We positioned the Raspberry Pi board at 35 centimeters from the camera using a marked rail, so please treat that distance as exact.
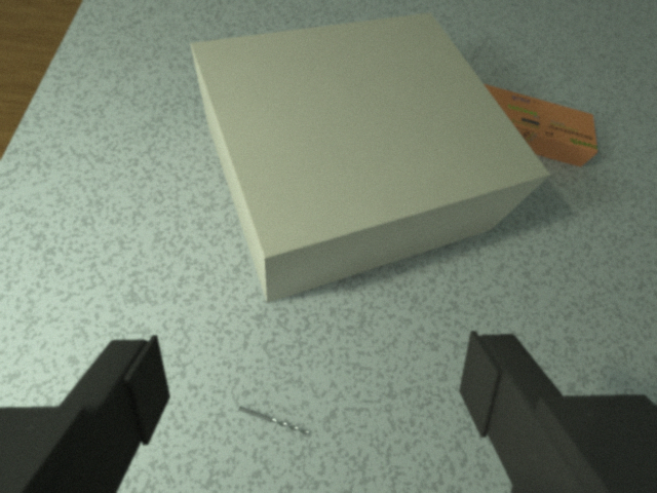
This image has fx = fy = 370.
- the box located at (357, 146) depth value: 30.1 centimeters
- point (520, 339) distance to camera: 35.3 centimeters
